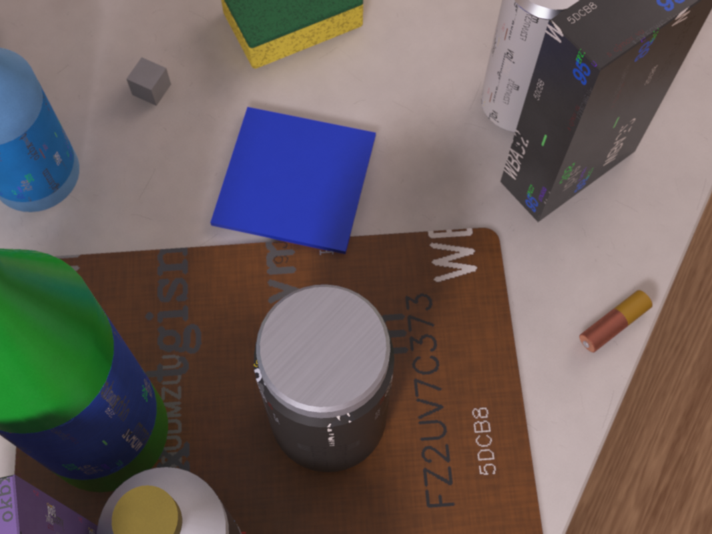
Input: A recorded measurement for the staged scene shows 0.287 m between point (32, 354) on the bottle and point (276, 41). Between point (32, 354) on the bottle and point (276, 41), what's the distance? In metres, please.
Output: 0.287
